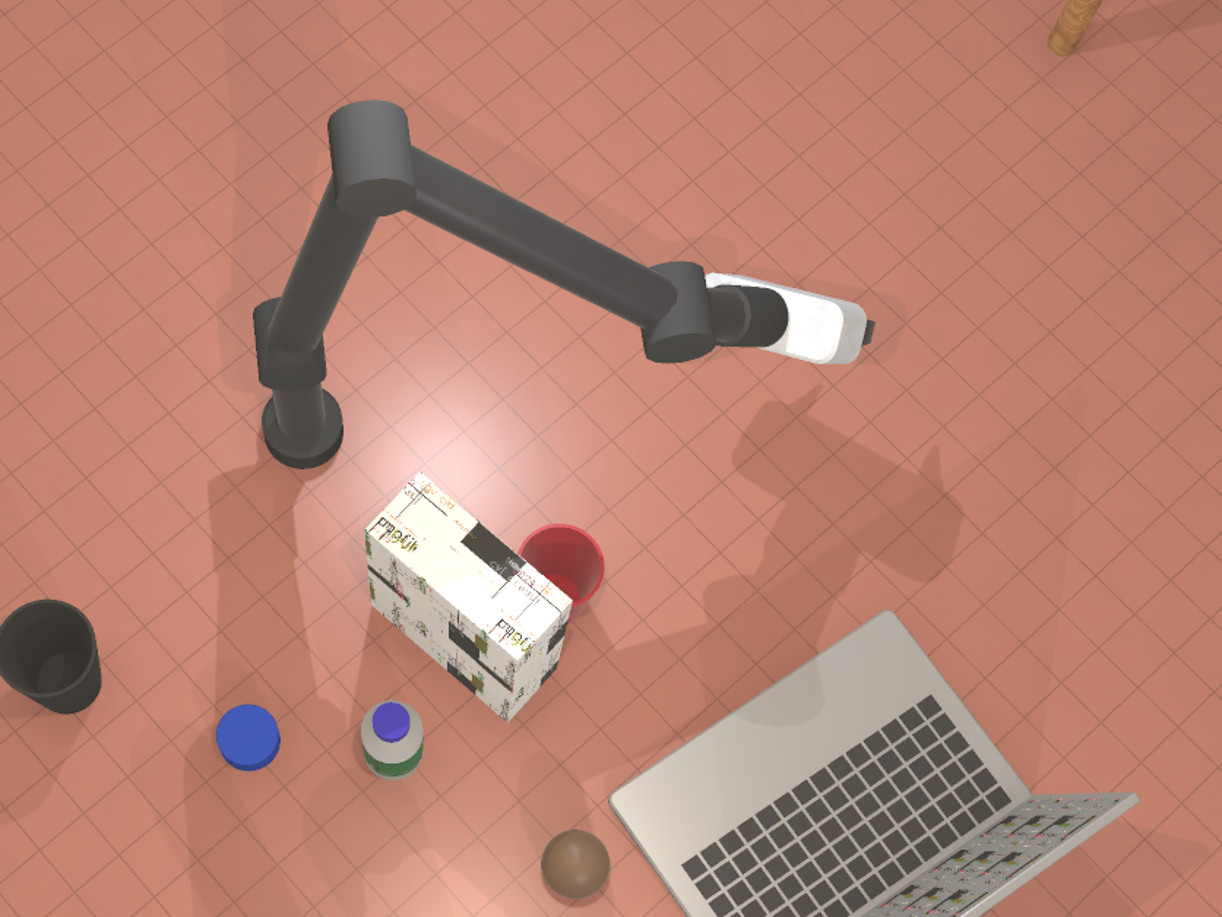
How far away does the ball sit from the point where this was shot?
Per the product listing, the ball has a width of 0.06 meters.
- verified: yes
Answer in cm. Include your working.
Real span ≈ 6.0 cm, as given
Opposite edges: (541, 864), (608, 864)
Apparent span = 608 - 541 = 67 px
Focal length ≈ 2010 px
Depth = focal length * real span / apparent span = 2010 * 6.0 / 67 = 180.0 cm
